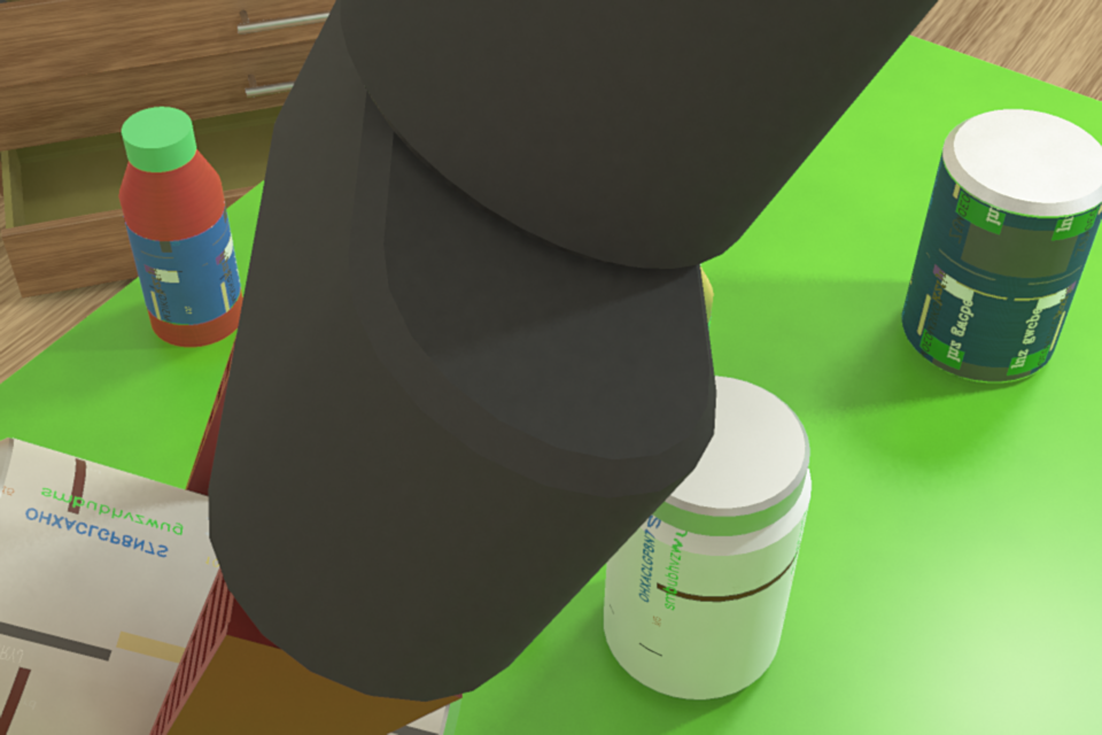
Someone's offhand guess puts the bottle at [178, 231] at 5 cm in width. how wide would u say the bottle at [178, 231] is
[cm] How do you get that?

Depth ≈ 67.8 cm
Endpoints: (128, 238), (227, 215)
Size in pixels = √((227 − 128)² + (238 − 215)²) = 102 px
Focal length ≈ 1490 px
True size = depth × size in pixels / focal length = 67.8 × 102 / 1490 = 4.6 cm
